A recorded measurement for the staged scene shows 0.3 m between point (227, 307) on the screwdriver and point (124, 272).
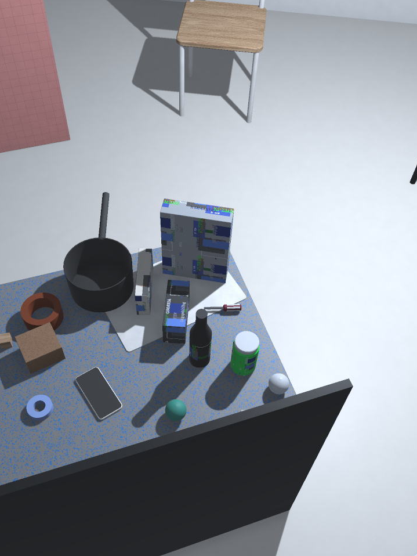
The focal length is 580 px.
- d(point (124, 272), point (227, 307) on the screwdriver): 0.3 m.
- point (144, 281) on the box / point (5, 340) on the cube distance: 0.4 m.
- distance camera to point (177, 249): 1.5 m.
